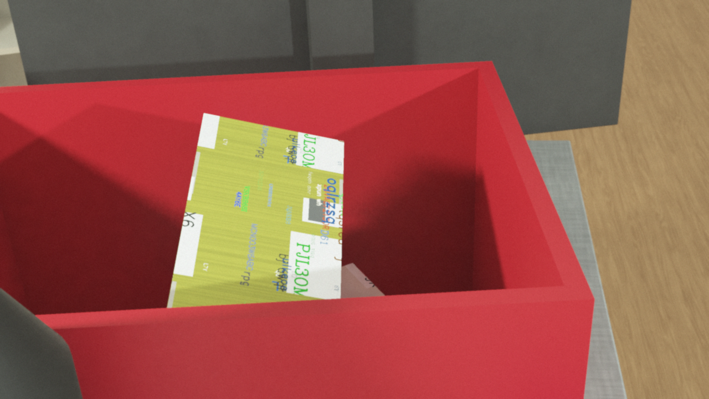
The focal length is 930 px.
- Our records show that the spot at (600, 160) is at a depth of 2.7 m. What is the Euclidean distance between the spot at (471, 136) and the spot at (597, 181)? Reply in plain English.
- The Euclidean distance from the spot at (471, 136) to the spot at (597, 181) measures 1.956 m.
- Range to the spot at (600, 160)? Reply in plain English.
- Along the camera's viewing axis, the spot at (600, 160) is 2.7 m out.
